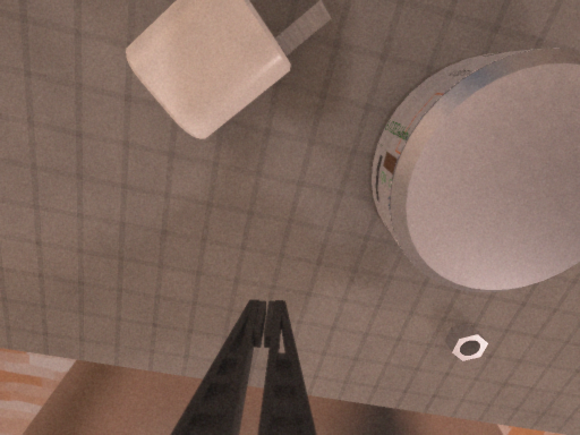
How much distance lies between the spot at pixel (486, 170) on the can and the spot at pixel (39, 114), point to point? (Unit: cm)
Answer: 16.4
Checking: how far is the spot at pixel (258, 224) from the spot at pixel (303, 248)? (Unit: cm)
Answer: 2.4
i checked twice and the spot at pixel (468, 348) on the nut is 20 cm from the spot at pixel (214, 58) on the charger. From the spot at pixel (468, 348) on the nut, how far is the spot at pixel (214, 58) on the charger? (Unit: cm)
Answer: 20
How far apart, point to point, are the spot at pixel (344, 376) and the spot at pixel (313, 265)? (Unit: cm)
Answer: 8.4
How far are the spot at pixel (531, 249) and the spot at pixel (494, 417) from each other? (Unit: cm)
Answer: 16.2
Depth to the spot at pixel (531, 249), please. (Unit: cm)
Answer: 12.7
